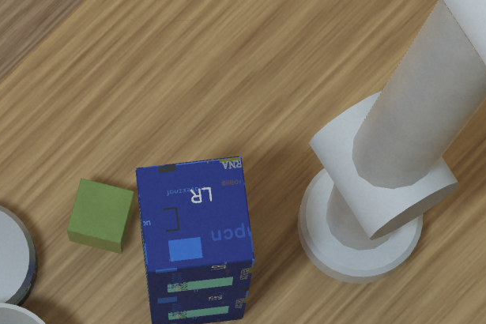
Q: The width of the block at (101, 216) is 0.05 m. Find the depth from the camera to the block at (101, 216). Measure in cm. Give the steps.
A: True size: about 5.0 cm (your figure)
Edges: (73, 208), (129, 223)
Size in pixels = sqrt((129 - 73)^2 + (223 - 208)^2) = 58 px
Focal length: about 1980 px
Depth = focal length * true size / size in pixels = 1980 * 5.0 / 58 = 170.7 cm
